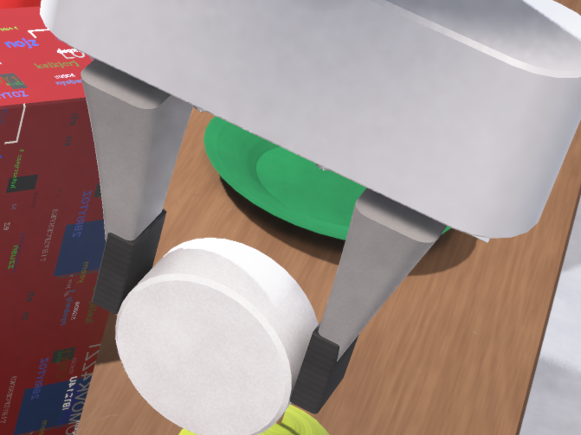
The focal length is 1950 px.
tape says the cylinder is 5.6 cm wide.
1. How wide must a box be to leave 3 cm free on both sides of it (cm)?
That would be 11.6 cm.
